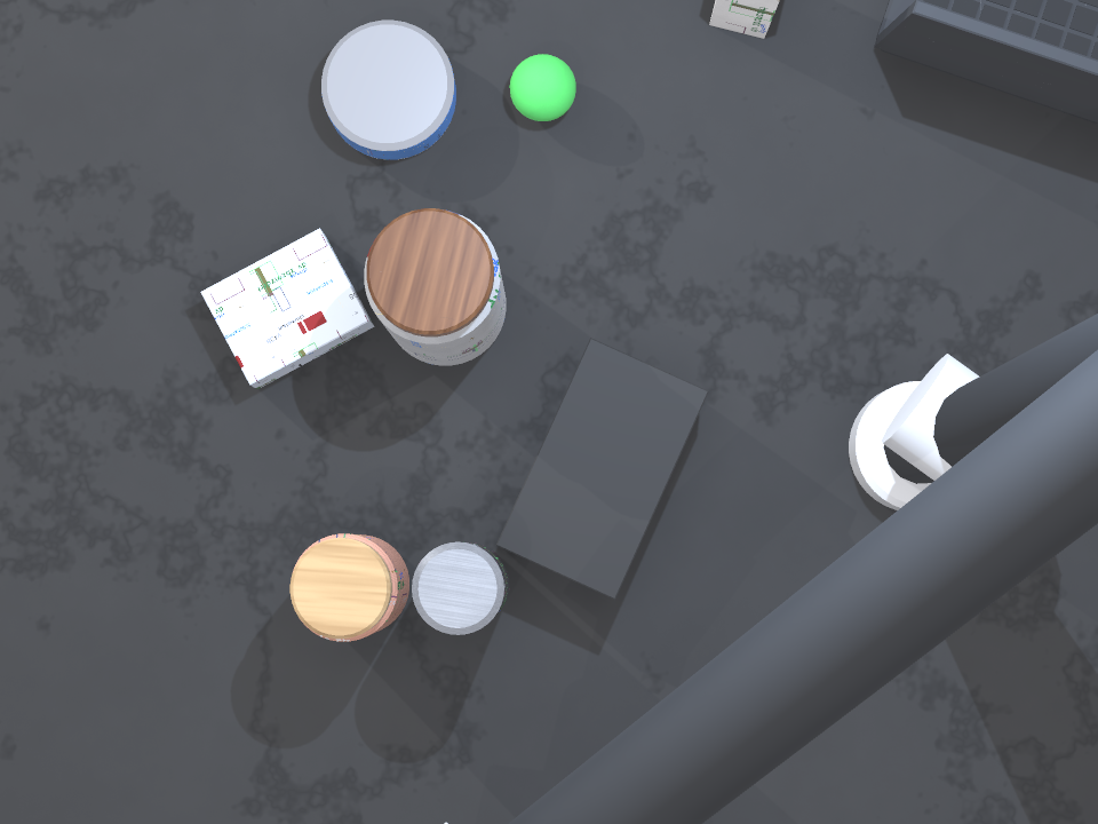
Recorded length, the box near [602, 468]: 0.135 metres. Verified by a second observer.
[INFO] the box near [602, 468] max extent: 0.135 metres
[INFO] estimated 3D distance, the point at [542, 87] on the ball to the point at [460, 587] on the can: 0.32 metres
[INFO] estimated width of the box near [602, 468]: 0.077 metres
